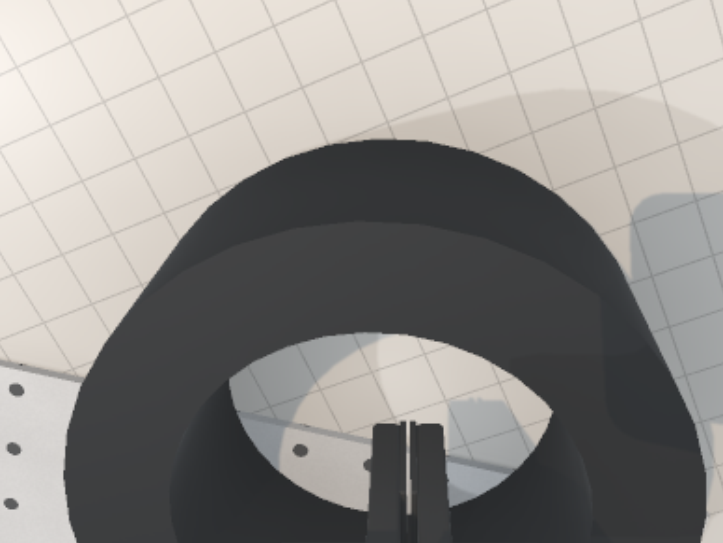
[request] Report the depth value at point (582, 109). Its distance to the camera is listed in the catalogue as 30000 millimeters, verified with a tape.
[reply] It looks closer to 175 millimeters, so I'd double-check that 30000 millimeters.
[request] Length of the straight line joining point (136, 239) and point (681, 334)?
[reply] 123 millimeters
